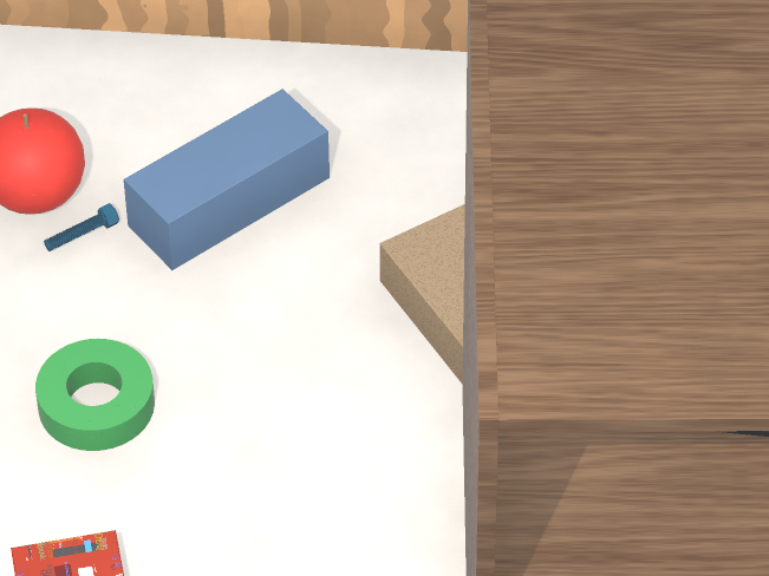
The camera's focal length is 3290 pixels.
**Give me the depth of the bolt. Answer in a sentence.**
The bolt sits 6.5ft from the camera.

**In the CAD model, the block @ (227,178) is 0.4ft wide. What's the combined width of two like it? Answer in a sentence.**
That would be 0.8ft.

